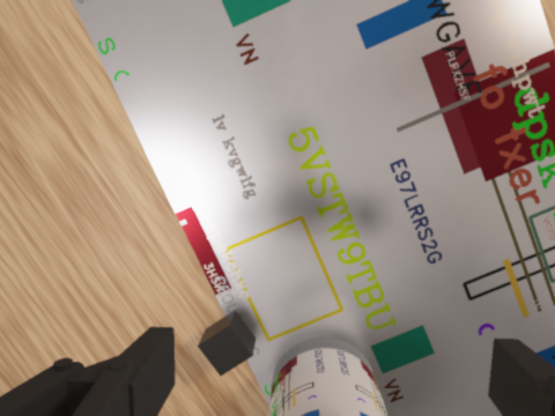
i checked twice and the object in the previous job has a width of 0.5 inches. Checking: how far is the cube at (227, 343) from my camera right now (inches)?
9.8
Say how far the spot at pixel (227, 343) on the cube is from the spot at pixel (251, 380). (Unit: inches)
1.9
